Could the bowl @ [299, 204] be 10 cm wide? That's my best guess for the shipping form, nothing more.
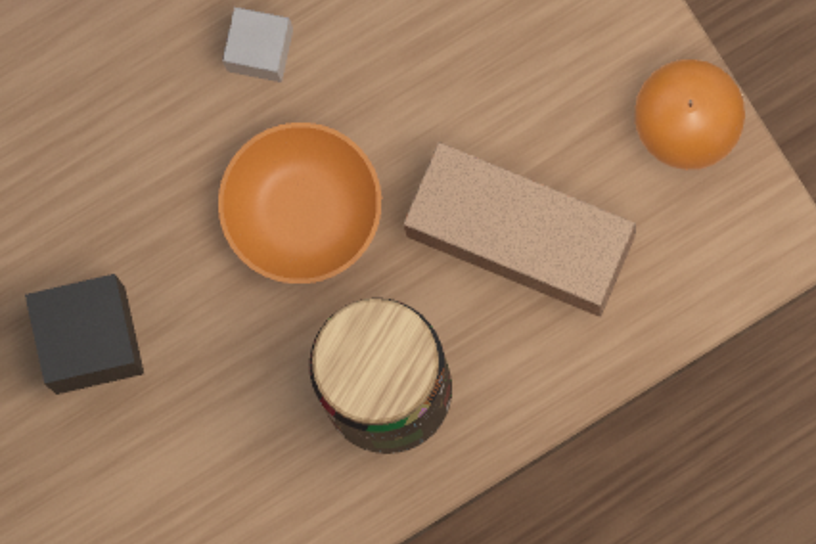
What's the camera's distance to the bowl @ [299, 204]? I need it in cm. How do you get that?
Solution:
Physical size ≈ 9.9 cm
Edges: (219, 203), (380, 203)
Size in pixels = 380 - 219 = 161 px
Focal length ≈ 4480 px
Depth = focal length * physical size / size in pixels = 4480 * 9.9 / 161 = 275.5 cm
